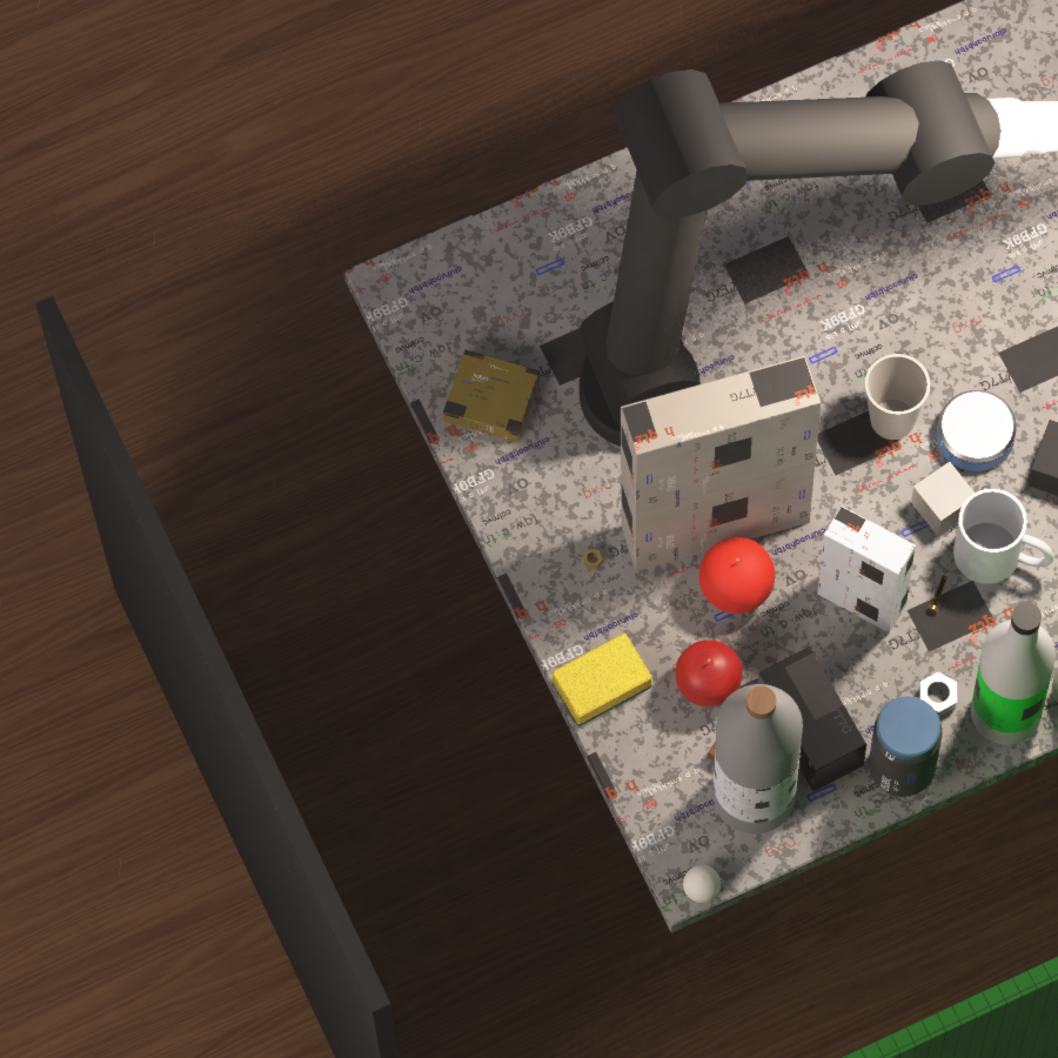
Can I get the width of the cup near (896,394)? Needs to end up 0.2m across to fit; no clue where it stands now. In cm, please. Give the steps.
Distance ≈ 549.4 cm
Edge pixels: (866, 396), (926, 396)
Size in the image = 926 - 866 = 60 px
Focal length ≈ 5060 px
Real size = distance × size in the image / focal length = 549.4 × 60 / 5060 = 6.5 cm
